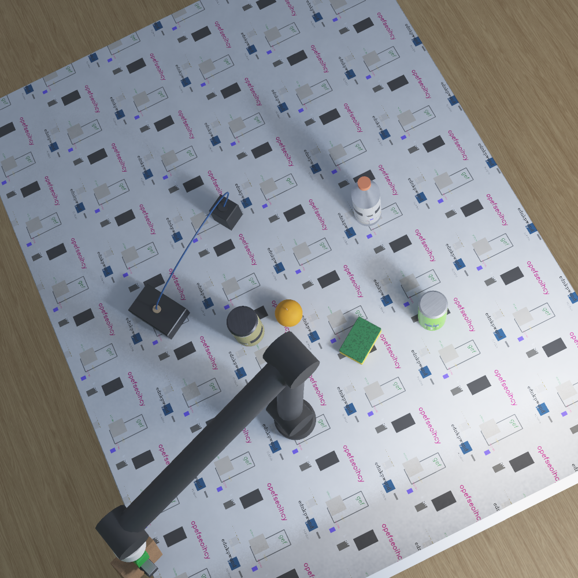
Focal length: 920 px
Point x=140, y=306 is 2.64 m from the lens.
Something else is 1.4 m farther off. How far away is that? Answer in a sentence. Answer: That comes to 4.04 m.
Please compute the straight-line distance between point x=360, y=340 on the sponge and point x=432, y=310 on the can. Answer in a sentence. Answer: The vector from point x=360, y=340 on the sponge to point x=432, y=310 on the can has a length of 0.23 m.
